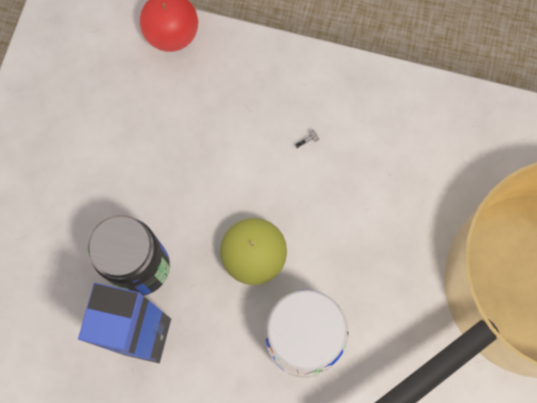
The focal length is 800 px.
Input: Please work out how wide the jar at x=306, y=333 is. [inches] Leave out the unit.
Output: 3.1
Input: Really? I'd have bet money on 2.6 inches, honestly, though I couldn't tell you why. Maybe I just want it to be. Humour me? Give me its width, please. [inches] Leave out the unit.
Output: 3.1
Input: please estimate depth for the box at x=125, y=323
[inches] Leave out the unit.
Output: 25.1
